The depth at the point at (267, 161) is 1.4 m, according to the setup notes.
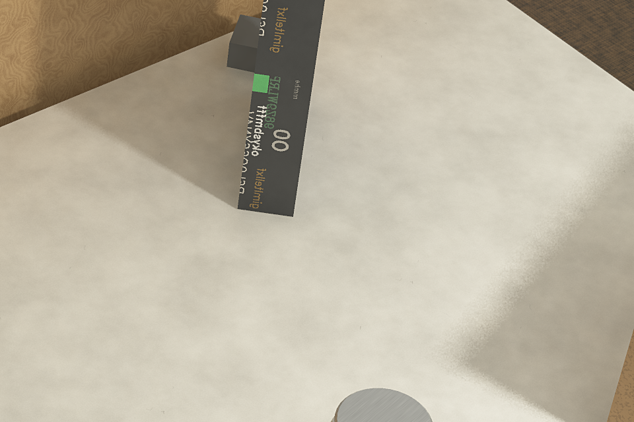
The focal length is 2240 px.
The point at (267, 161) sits 1.4 m from the camera.
